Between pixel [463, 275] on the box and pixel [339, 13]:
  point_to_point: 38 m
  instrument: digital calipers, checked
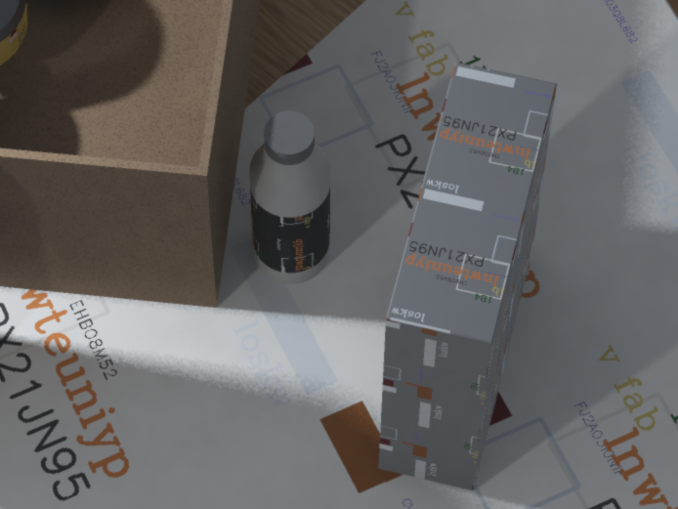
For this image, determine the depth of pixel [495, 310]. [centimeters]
148 cm.
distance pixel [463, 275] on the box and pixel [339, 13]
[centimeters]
I think there's been a mix-up: it looks like 38 cm, not 38 m.
